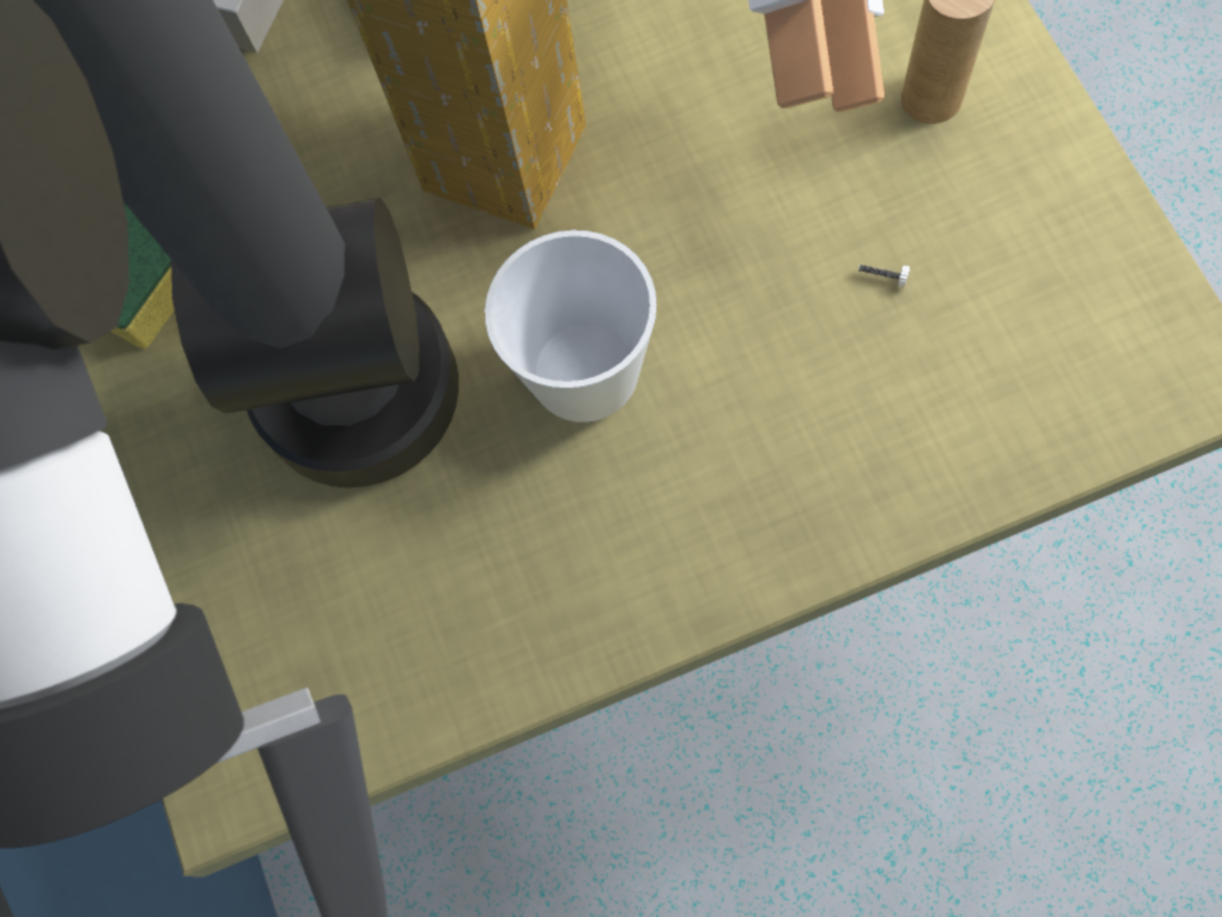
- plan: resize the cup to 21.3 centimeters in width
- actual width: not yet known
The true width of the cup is 8.9 centimeters.
